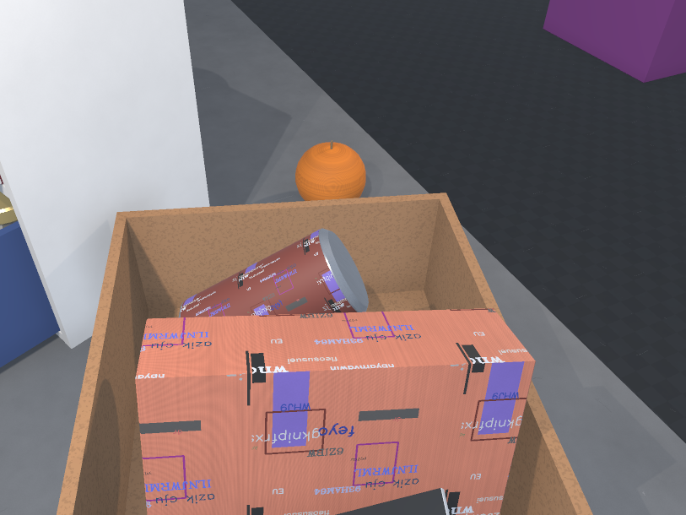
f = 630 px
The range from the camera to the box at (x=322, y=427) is 356 mm.
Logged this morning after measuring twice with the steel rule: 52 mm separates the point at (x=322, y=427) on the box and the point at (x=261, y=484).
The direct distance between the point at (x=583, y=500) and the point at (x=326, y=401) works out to 162 mm.
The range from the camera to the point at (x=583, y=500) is 369 mm.
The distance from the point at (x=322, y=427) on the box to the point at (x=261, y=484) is 52 mm.
